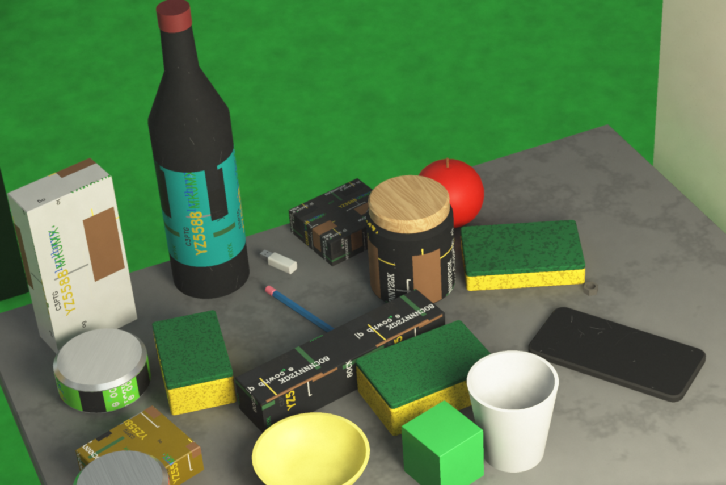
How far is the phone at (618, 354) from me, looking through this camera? The camera depth at the phone at (618, 354) is 1.49 m.
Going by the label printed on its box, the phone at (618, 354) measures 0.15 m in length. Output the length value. The longest visible dimension of the phone at (618, 354) is 0.15 m.
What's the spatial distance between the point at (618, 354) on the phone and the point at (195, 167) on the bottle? From the point at (618, 354) on the phone to the point at (195, 167) on the bottle it is 0.42 m.
